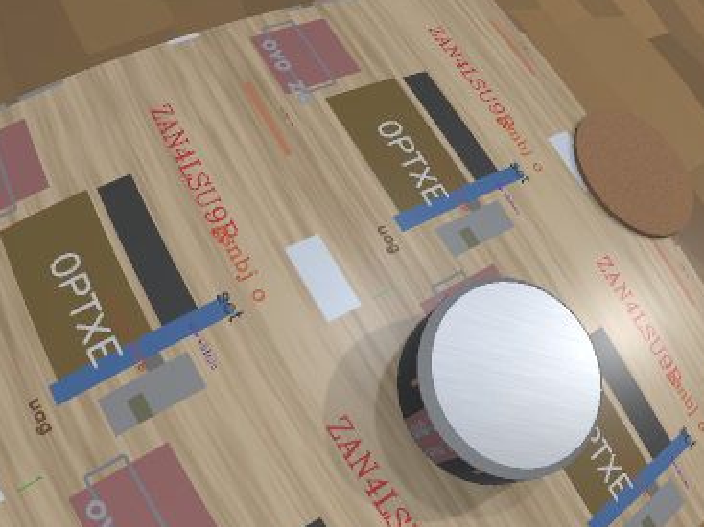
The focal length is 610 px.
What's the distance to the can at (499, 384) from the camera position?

Roughly 8.8 in.

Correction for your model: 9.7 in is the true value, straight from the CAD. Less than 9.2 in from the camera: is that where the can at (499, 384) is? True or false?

False.

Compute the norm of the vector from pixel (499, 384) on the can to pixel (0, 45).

Roughly 13 in.

